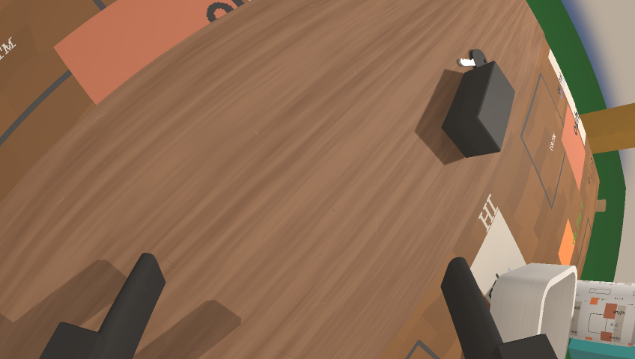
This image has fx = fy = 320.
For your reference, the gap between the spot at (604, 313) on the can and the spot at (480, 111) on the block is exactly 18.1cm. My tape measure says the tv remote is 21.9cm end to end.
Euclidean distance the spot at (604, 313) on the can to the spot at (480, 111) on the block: 18.1cm
